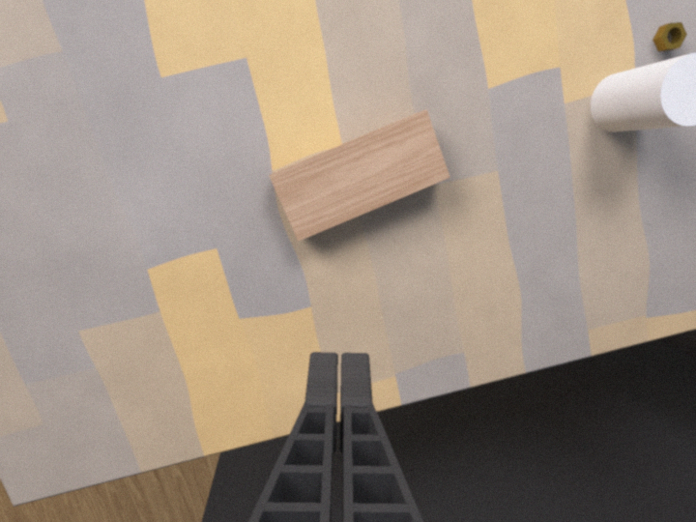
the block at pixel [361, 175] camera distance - 9.1 inches
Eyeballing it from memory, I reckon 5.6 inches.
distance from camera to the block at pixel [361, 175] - 9.1 inches
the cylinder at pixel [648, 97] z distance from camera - 8.4 inches
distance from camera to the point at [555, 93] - 10 inches
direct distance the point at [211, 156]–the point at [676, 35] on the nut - 10.2 inches
